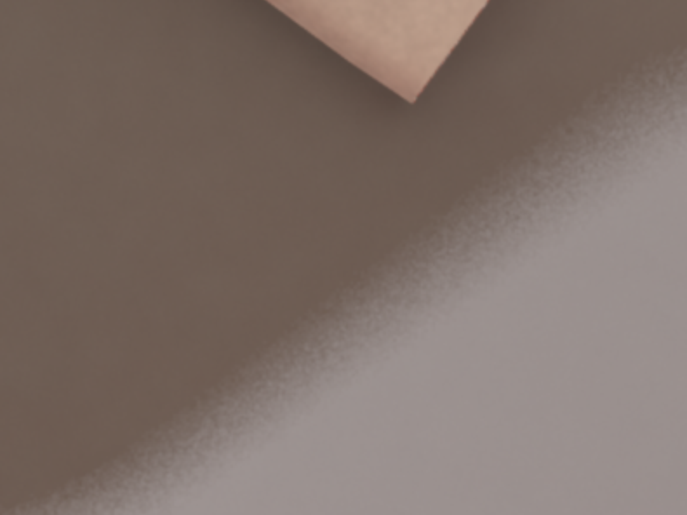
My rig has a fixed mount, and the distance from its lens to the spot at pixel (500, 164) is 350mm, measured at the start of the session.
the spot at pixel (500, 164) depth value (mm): 350
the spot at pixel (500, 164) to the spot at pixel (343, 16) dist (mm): 20
